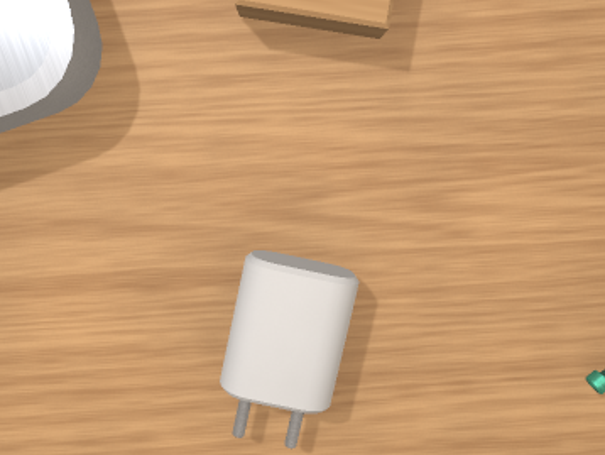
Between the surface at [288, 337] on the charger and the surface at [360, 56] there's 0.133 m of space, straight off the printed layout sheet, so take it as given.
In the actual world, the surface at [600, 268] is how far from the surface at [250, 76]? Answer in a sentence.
Taking depth into account, the surface at [600, 268] and the surface at [250, 76] are 0.192 m apart.
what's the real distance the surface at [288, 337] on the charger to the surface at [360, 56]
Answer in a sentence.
Measured point to point, the surface at [288, 337] on the charger and the surface at [360, 56] are 0.133 m apart.
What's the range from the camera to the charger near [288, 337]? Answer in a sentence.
The camera sees the charger near [288, 337] at a depth of 0.269 m.
